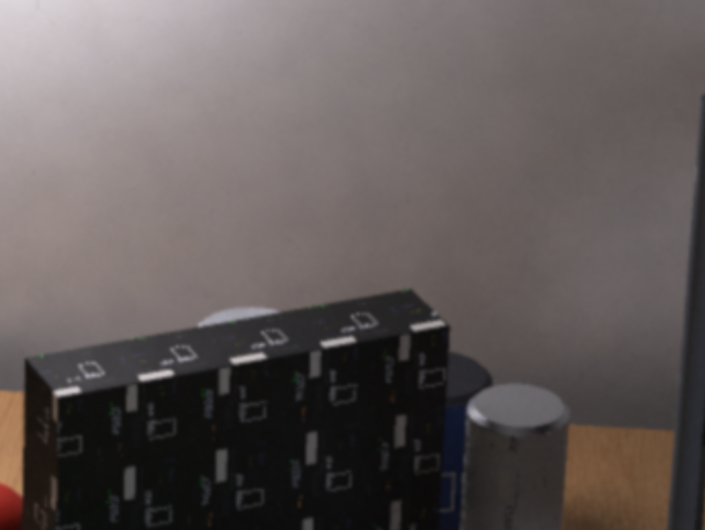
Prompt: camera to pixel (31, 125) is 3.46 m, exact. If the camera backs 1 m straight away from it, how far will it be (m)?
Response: 4.46 m

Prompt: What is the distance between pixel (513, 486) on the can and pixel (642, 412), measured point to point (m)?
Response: 0.32 m

